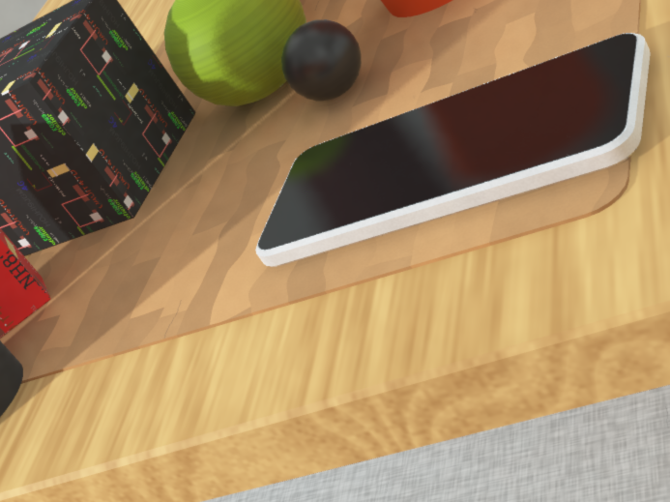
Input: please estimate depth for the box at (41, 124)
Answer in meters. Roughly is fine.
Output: The box at (41, 124) sits about 0.52 metres away.
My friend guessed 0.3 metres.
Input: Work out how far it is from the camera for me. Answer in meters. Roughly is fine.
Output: Around 0.52 metres.
